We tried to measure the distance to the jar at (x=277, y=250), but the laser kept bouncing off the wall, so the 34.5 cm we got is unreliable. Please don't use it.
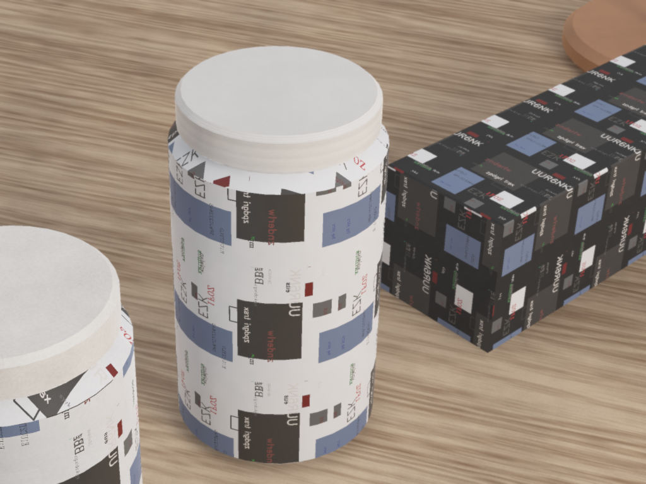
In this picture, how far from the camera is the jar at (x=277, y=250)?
46.8 cm
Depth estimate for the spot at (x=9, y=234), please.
42.4 cm
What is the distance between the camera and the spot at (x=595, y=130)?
62.9 cm
